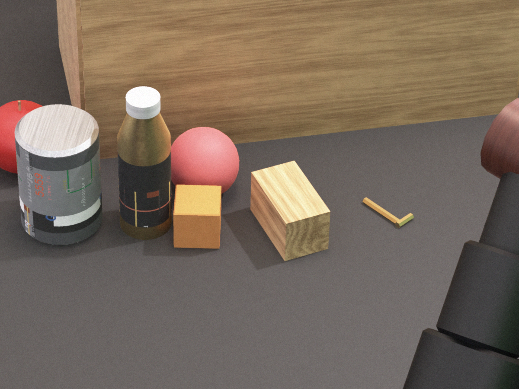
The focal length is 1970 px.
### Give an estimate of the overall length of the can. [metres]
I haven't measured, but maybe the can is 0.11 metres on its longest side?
approximately 0.13 metres

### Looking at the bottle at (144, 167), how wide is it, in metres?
approximately 0.05 metres

